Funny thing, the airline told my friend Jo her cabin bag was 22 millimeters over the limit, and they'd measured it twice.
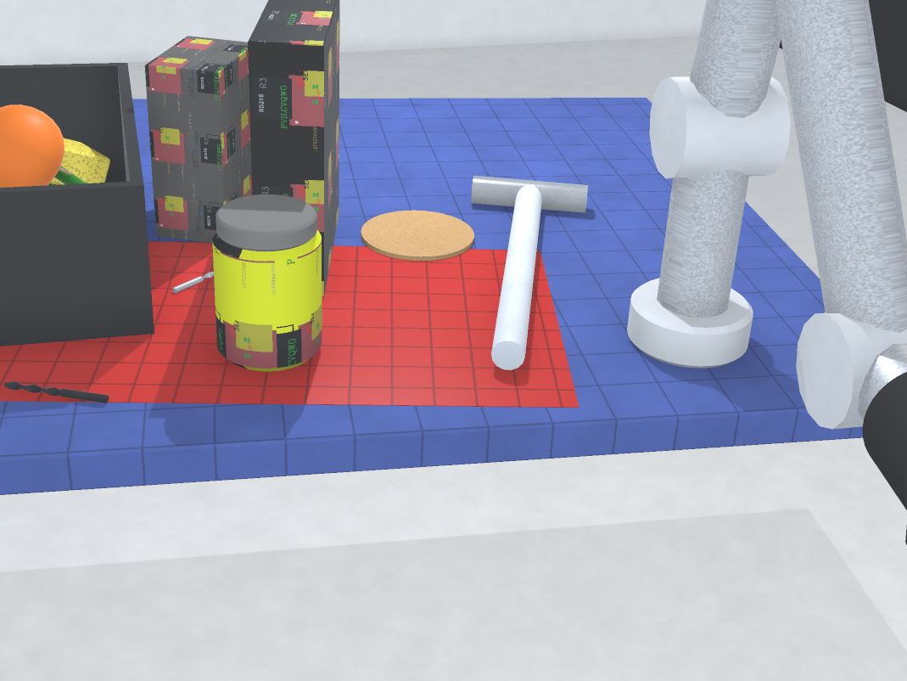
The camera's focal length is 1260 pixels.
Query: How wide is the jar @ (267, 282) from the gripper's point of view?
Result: 74 millimeters
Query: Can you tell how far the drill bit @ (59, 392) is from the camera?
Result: 859 millimeters
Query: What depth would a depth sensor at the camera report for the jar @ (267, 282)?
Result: 871 millimeters
